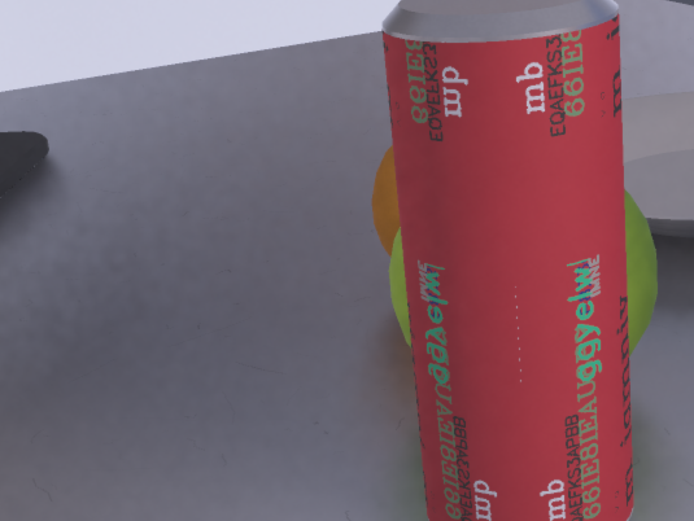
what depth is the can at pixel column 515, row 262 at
297 mm.

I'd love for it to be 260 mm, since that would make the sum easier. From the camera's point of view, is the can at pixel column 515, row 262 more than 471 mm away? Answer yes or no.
No.

